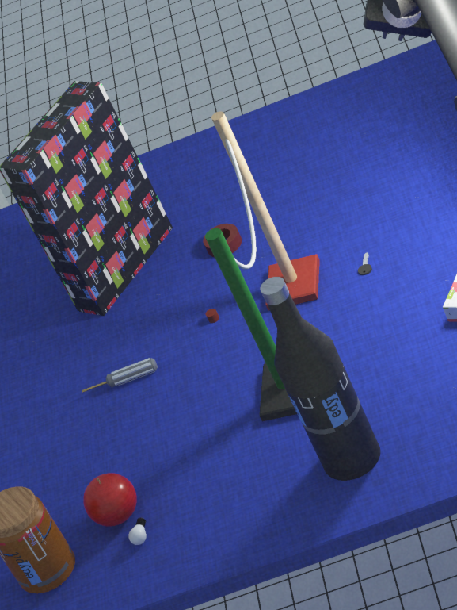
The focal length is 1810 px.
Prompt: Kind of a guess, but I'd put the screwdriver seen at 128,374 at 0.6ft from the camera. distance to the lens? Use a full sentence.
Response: Seen from the camera, the screwdriver seen at 128,374 lies at a depth of 8.3ft.

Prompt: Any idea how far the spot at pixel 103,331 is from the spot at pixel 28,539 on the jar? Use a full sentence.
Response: The vector from the spot at pixel 28,539 on the jar to the spot at pixel 103,331 has a length of 1.6ft.

